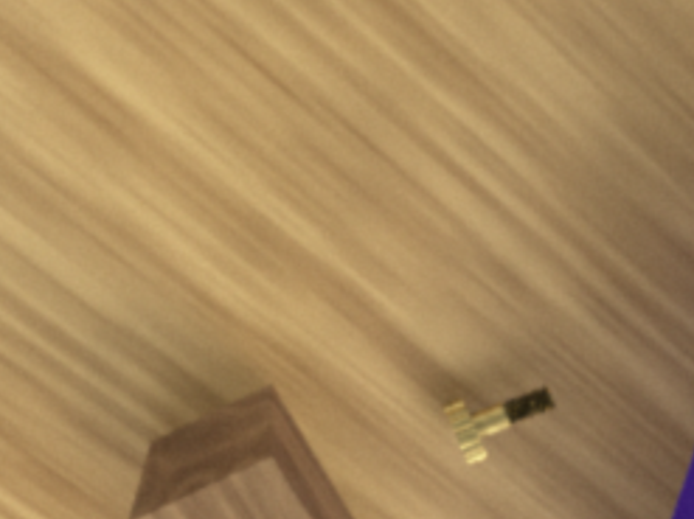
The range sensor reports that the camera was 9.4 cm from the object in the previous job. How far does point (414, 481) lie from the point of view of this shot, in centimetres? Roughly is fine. It's 19 cm away.
